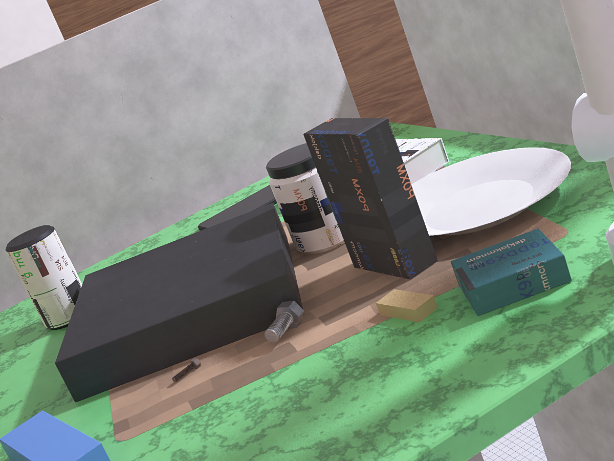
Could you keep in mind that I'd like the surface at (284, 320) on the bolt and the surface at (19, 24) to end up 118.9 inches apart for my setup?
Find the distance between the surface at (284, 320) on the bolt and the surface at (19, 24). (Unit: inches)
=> 97.5 inches
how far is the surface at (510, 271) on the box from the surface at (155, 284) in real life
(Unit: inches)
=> 17 inches
